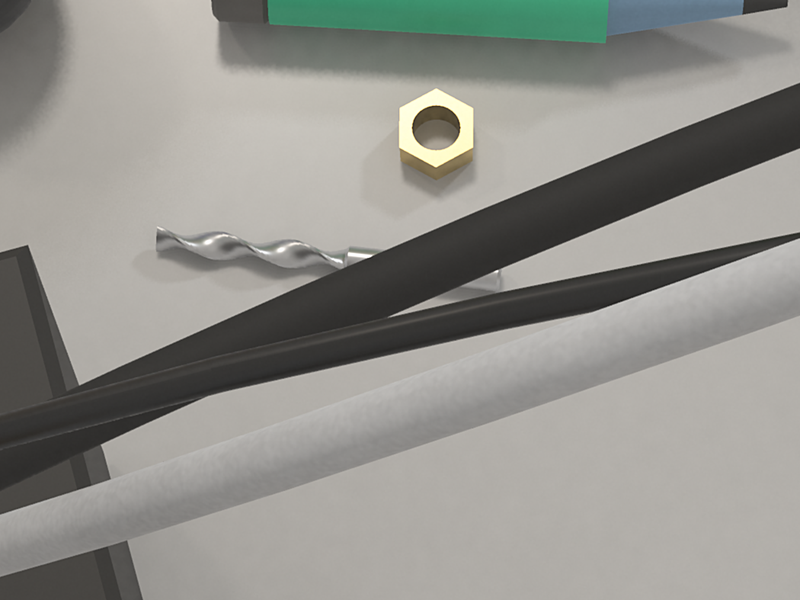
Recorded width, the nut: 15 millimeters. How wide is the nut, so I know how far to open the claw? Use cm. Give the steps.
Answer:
Physical size = 1.5 cm (as stated)
No estimate is needed, so the answer is 1.5 cm.
